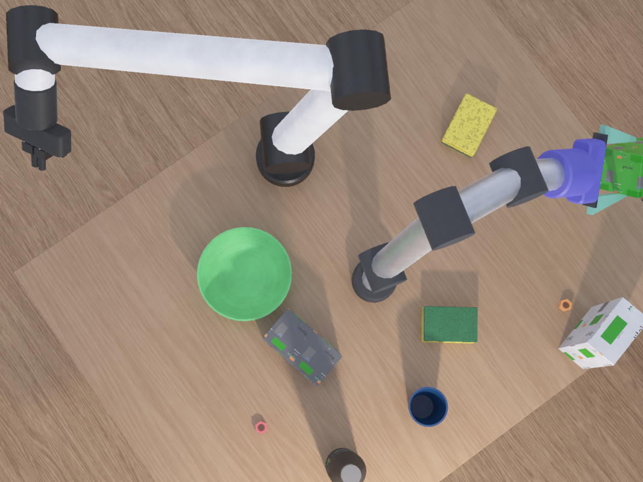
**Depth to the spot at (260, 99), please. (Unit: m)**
2.7

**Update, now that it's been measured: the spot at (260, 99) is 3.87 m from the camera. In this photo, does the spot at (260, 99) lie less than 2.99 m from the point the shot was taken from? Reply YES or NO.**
NO

